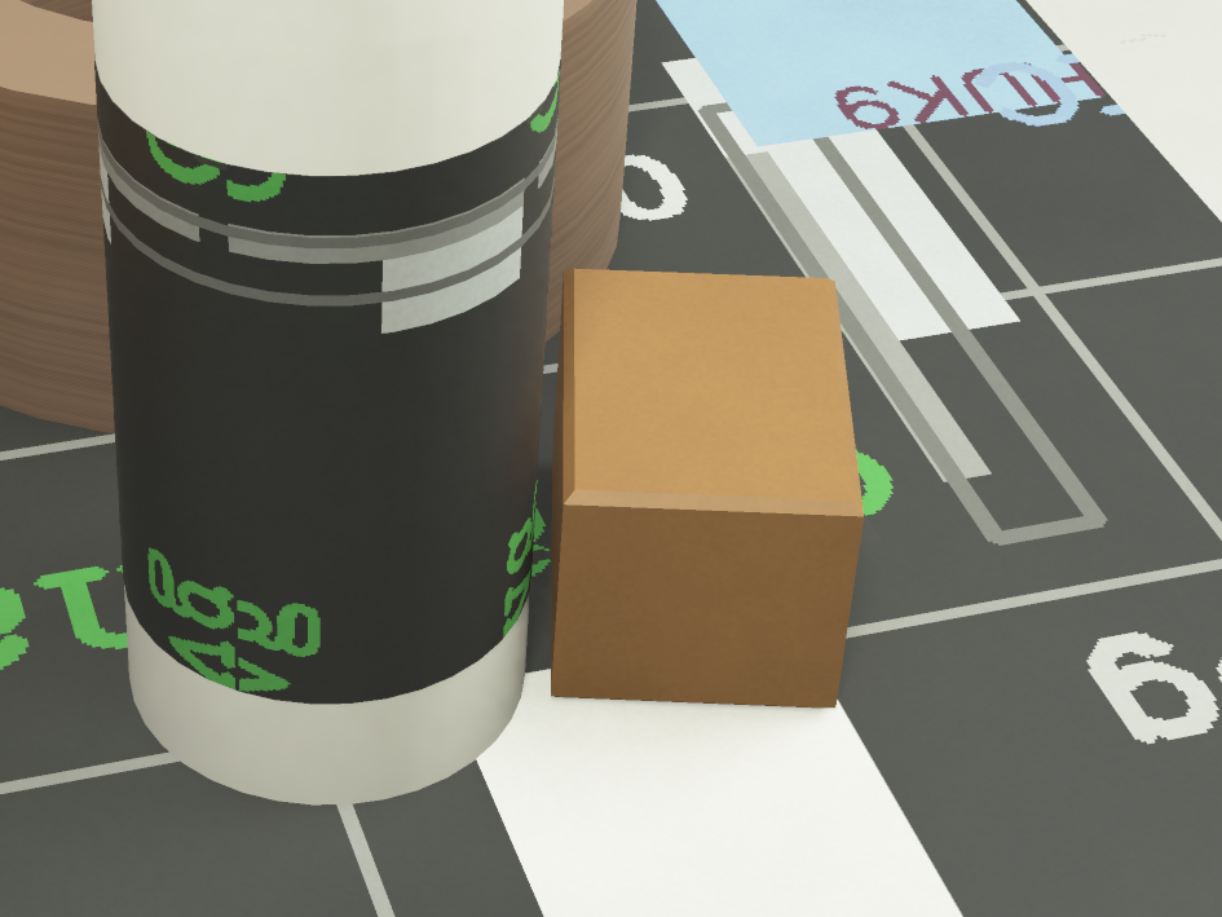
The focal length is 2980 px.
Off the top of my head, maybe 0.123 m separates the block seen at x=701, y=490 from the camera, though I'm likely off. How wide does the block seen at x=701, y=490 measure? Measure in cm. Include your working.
Distance ≈ 31.9 cm
Opposite edges: (552, 482), (860, 494)
Apparent size = √((860 − 552)² + (494 − 482)²) = 308 px
Real size = distance × apparent size / focal length = 31.9 × 308 / 2980 = 3.3 cm
